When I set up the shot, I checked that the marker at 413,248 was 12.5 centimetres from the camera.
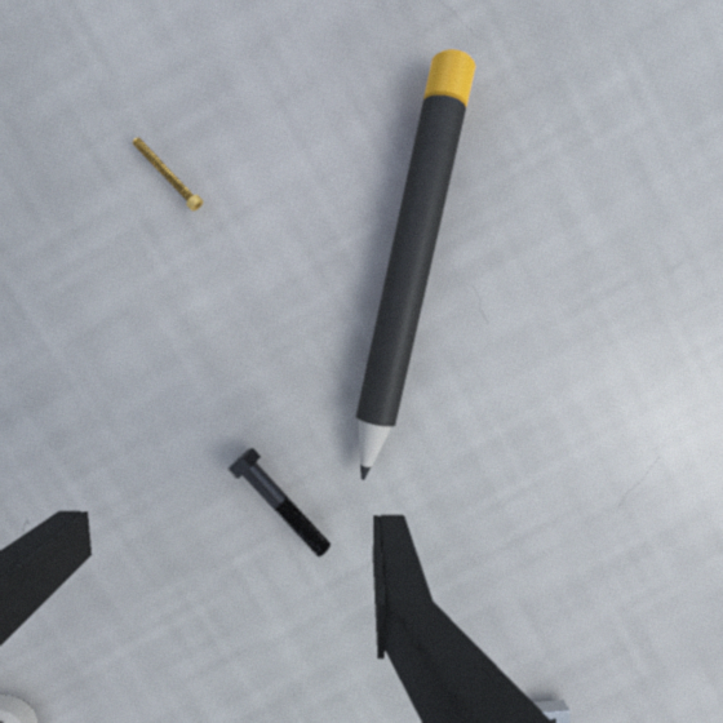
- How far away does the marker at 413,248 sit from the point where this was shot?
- 12.5 centimetres.
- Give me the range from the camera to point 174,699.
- 15.1 centimetres.
